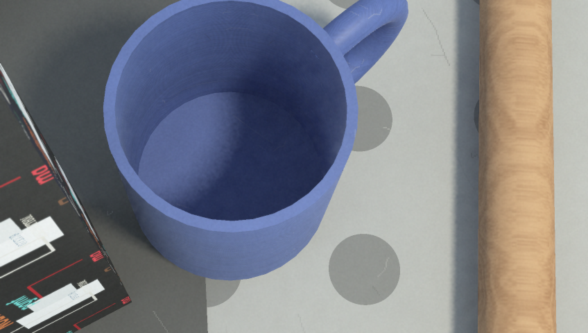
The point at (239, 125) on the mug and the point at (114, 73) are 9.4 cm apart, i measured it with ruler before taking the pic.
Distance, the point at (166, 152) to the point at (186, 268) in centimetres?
A string stretched from the point at (166, 152) to the point at (186, 268) would measure 4.6 cm.
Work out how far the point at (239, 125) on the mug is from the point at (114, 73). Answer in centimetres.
A straight line from the point at (239, 125) on the mug to the point at (114, 73) would be 9.4 cm long.
